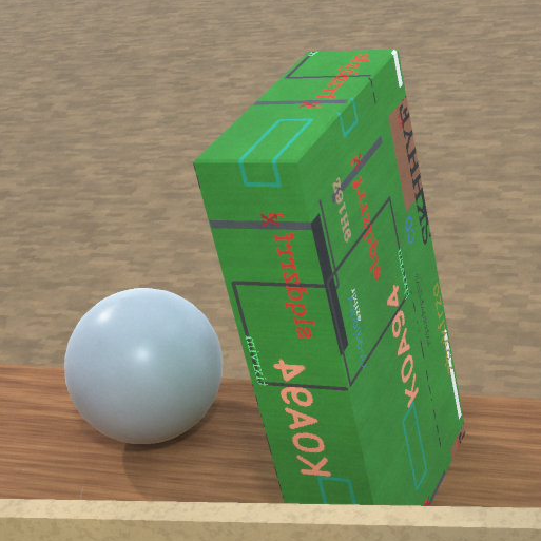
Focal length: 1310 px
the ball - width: 6.5 centimetres
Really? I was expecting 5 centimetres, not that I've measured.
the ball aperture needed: 6.5 centimetres
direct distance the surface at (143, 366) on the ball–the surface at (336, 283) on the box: 14.6 centimetres
